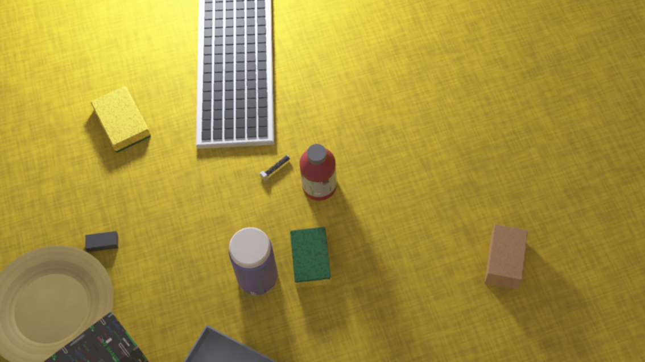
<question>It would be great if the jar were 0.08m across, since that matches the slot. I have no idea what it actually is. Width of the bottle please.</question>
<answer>roughly 0.06m</answer>
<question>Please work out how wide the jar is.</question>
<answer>roughly 0.06m</answer>
